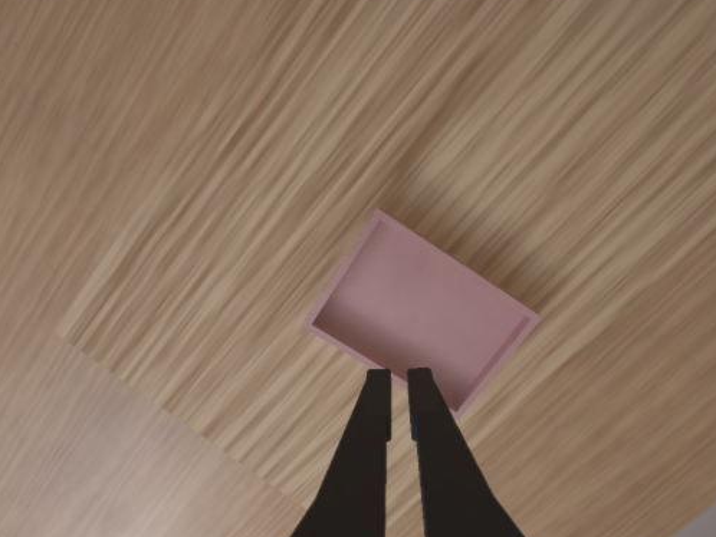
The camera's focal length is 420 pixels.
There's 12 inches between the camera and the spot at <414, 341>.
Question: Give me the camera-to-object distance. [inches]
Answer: 12 inches

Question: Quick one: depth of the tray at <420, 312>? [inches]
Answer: ~11.8 inches

